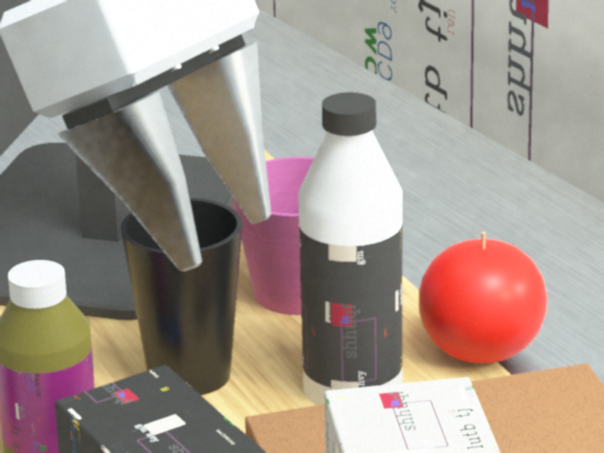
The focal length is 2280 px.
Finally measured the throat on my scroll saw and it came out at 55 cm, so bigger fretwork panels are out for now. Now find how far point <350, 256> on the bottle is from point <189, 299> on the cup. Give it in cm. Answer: approximately 9.8 cm
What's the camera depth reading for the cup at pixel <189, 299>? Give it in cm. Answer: approximately 128.8 cm
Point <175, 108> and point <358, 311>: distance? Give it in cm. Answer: approximately 46 cm
